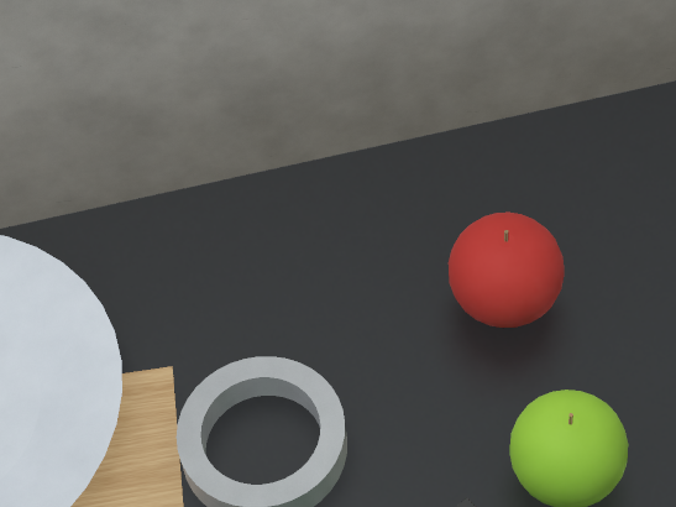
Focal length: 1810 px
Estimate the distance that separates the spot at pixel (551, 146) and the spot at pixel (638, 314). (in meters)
0.15 metres
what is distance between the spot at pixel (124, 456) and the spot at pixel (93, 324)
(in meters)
0.09 metres
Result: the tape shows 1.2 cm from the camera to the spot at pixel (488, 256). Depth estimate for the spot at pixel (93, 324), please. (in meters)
1.22 metres
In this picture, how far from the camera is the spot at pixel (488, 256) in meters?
It looks closer to 1.17 metres, so I'd double-check that 1.2 cm.
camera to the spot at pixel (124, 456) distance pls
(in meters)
1.18 metres
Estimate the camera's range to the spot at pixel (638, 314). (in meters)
1.21 metres
